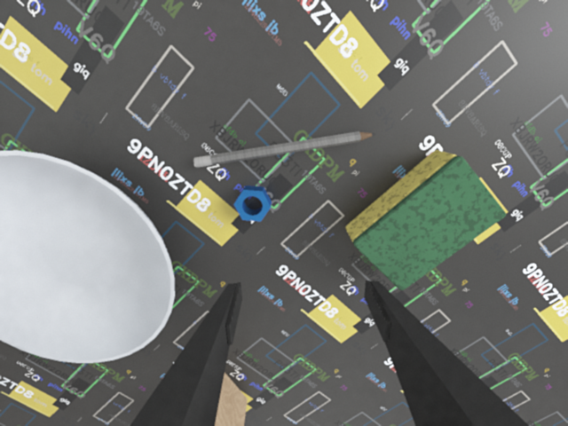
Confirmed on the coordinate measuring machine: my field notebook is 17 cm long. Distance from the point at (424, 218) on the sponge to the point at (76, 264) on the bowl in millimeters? 298
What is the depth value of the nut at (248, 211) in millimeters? 226
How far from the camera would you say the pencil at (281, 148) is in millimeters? 208
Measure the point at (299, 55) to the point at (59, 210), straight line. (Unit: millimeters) 231
